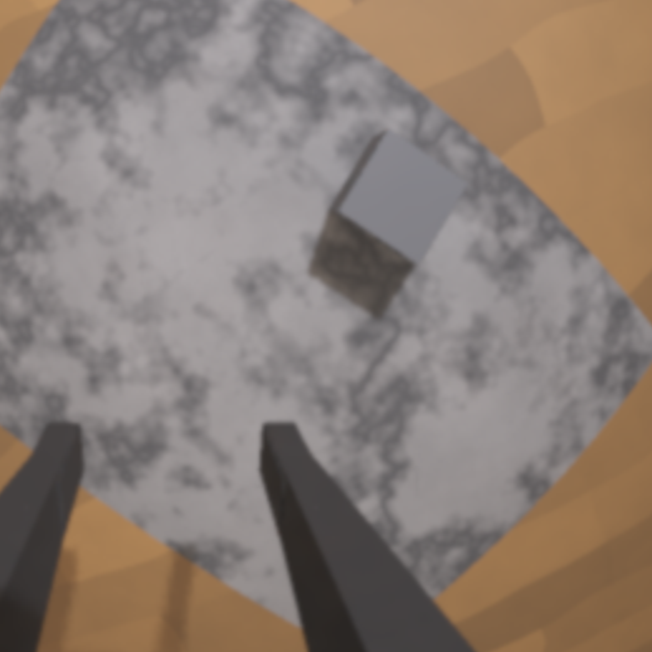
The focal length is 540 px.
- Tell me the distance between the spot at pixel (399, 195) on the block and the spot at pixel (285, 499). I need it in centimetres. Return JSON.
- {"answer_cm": 14.7}
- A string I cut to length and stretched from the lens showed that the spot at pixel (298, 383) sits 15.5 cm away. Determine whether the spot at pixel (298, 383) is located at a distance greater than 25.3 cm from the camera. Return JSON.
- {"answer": false}
